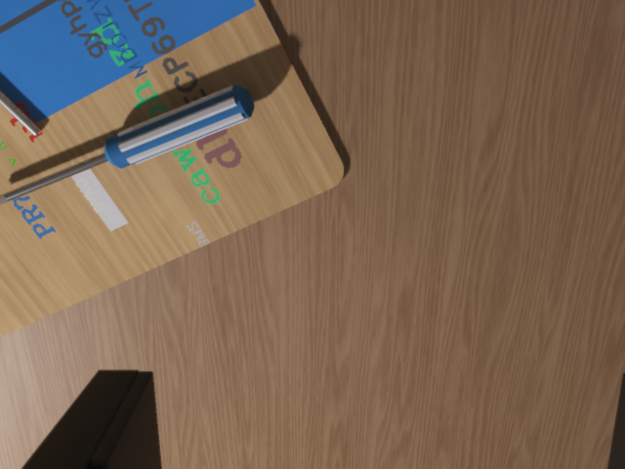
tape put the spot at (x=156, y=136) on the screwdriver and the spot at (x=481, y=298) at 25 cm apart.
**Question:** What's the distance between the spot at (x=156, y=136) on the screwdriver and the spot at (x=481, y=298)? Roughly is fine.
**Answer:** 25 cm.

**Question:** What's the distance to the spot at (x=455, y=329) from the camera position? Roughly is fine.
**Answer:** 47 cm.

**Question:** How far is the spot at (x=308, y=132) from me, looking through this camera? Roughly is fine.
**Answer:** 41 cm.

